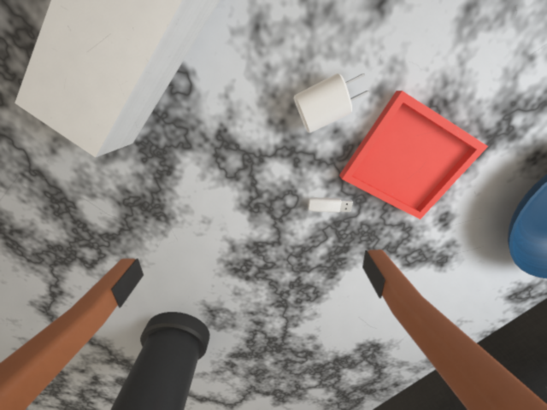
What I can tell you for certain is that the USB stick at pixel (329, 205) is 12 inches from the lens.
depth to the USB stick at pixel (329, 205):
12 inches
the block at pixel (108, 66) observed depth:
7.4 inches
